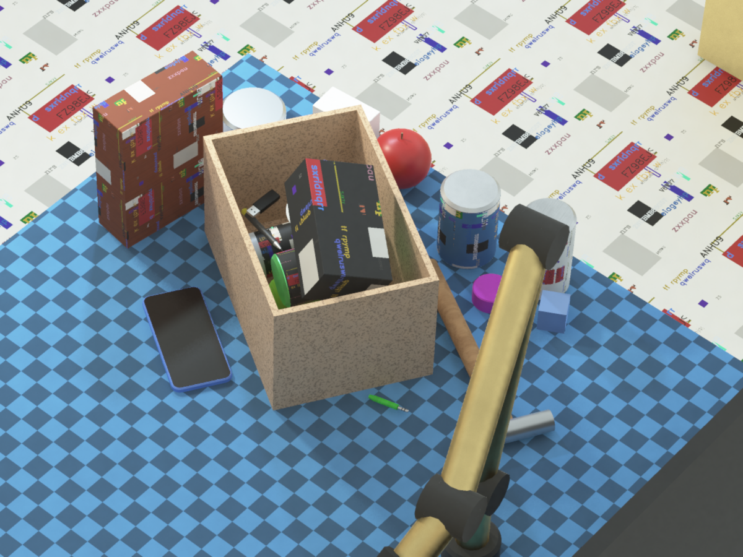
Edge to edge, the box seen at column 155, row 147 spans 0.18 meters.
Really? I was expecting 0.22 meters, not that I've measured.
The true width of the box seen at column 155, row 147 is 0.18 meters.
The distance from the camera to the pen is 3.67 meters.
